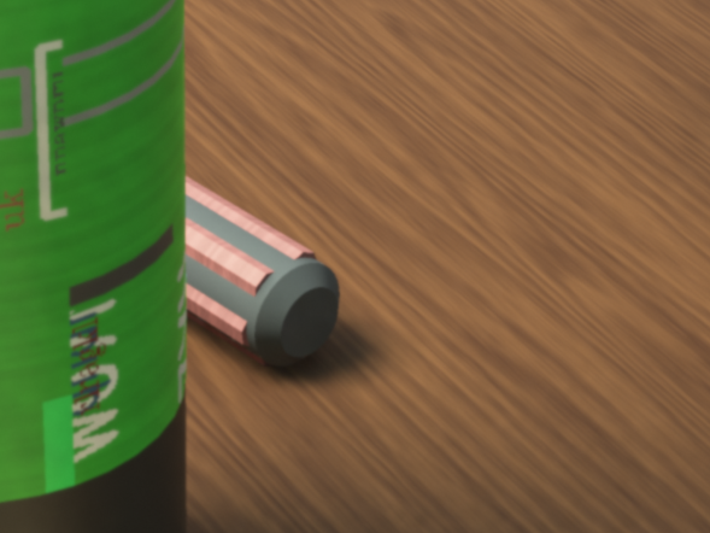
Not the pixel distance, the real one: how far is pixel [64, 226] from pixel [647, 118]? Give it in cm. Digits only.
22
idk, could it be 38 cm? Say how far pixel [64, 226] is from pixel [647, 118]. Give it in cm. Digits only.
22
